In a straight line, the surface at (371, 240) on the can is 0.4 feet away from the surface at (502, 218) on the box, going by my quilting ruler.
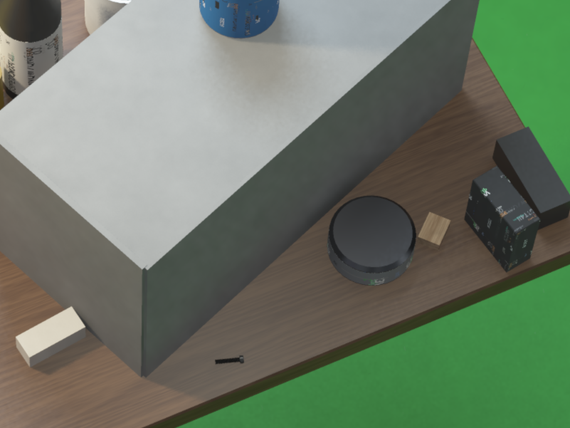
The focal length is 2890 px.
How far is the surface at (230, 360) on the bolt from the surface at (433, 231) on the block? Measured point to point, the surface at (230, 360) on the bolt and the surface at (433, 231) on the block are 0.8 feet apart.
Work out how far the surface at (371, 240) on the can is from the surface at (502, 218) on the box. The straight-line distance between the surface at (371, 240) on the can and the surface at (502, 218) on the box is 0.4 feet.
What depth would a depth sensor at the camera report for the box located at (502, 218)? Measured from the camera, the box located at (502, 218) is 8.6 feet away.
